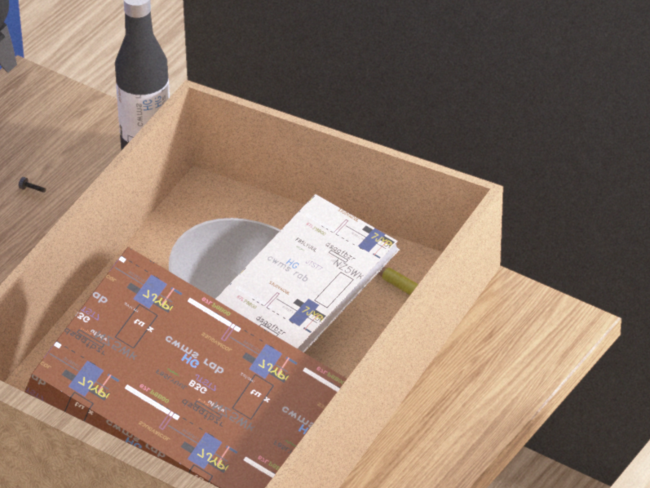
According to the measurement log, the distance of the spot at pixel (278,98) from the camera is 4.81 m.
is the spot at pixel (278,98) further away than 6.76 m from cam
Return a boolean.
False
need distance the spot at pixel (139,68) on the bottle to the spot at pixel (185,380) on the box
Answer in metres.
The vector from the spot at pixel (139,68) on the bottle to the spot at pixel (185,380) on the box has a length of 0.55 m.
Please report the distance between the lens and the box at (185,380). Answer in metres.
In camera coordinates, the box at (185,380) has a depth of 3.73 m.
